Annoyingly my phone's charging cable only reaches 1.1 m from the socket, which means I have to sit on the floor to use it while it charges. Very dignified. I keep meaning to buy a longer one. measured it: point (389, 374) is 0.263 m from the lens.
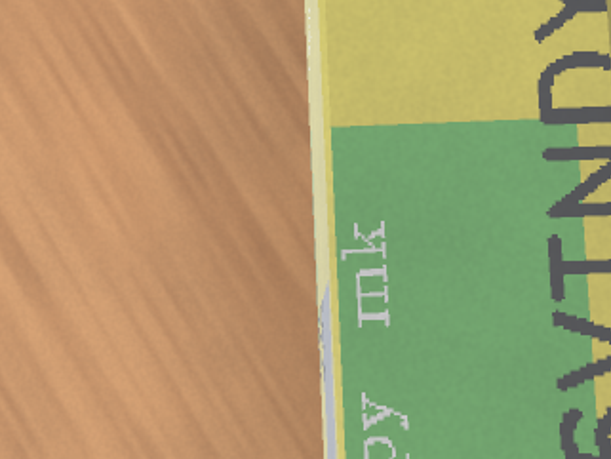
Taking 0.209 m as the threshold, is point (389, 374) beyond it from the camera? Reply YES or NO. YES
